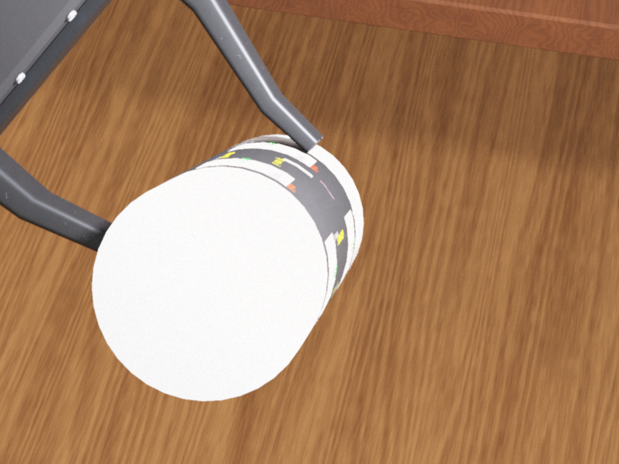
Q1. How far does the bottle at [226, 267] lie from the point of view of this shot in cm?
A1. 60.7

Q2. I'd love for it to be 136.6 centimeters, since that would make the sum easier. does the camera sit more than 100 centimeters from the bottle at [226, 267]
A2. No.

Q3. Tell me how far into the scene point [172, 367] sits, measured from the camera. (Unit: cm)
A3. 61.4

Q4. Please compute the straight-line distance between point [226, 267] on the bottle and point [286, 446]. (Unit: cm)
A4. 139.8

